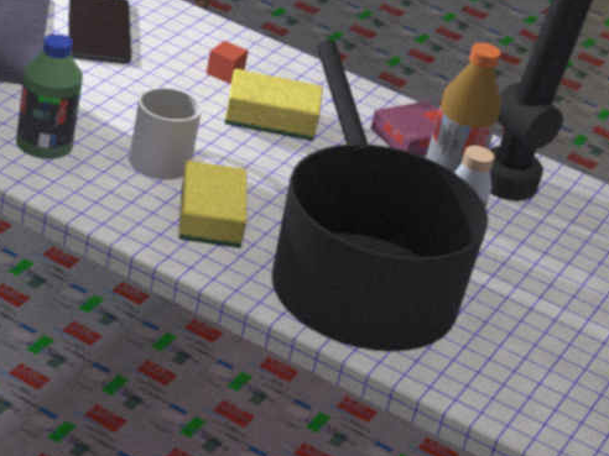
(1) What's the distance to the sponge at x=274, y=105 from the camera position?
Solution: 203 cm
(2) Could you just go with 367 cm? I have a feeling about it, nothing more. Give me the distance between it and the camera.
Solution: 203 cm
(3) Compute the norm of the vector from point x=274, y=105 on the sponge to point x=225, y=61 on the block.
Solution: 12 cm
